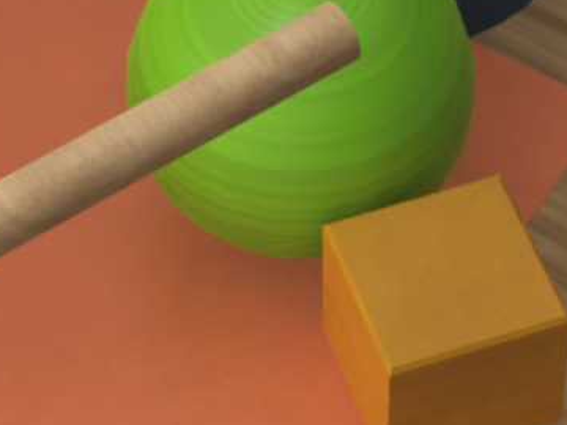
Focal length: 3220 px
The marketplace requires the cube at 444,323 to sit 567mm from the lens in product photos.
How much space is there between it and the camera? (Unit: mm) 648mm.
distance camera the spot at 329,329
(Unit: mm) 688mm.
